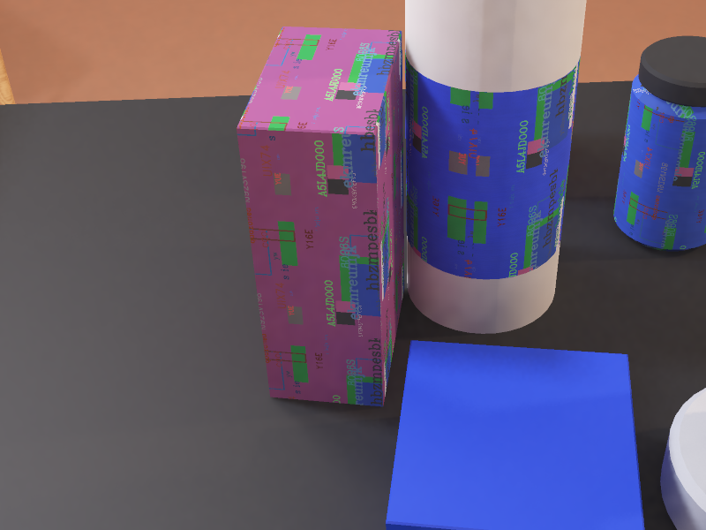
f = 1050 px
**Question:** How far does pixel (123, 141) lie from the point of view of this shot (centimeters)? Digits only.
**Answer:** 76.9

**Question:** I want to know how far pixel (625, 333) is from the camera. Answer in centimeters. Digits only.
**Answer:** 58.9

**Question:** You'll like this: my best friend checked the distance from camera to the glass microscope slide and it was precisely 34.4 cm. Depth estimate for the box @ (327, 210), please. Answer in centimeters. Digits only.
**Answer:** 47.6

